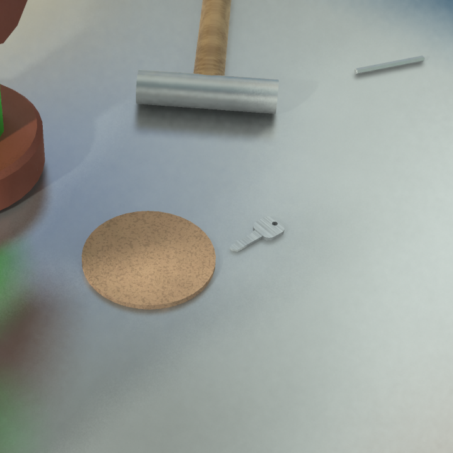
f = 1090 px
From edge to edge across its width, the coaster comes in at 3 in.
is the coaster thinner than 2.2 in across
No.
